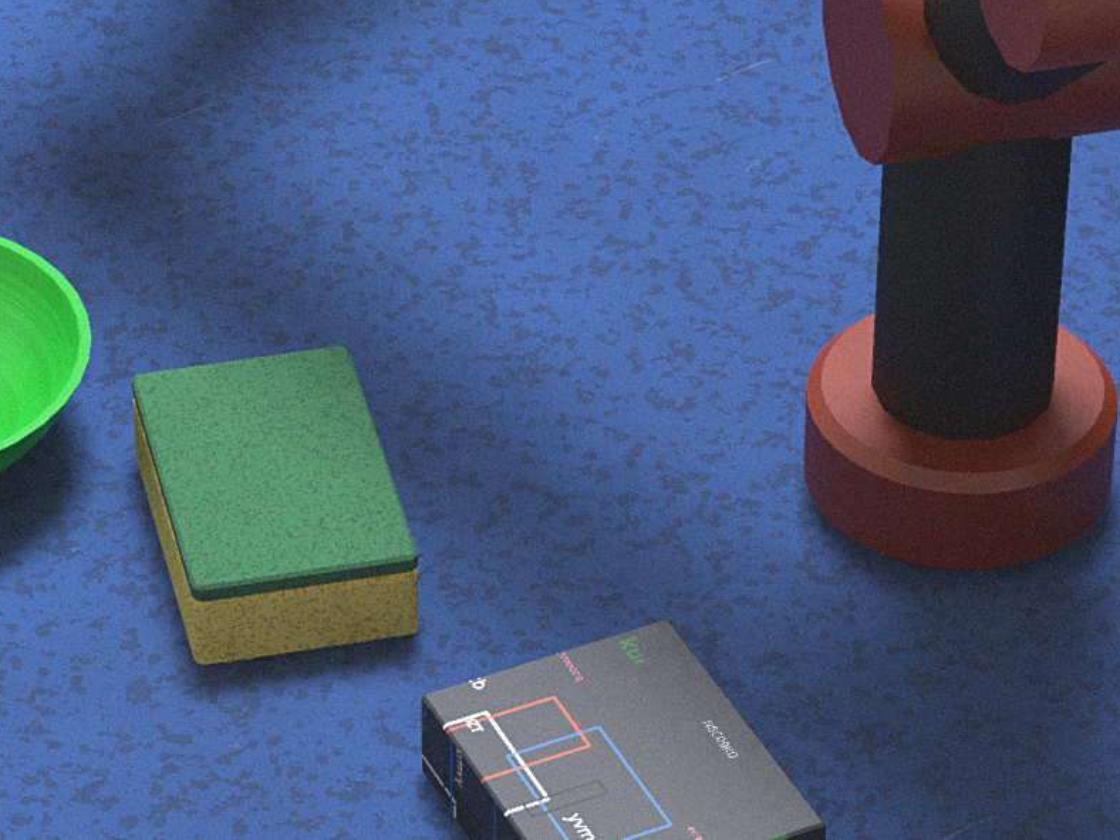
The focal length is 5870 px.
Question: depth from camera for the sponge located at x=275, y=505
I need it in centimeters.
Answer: 161 cm

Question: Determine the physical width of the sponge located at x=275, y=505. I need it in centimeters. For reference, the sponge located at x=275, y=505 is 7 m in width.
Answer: That 7 m doesn't fit this picture. I'd estimate 7 cm.

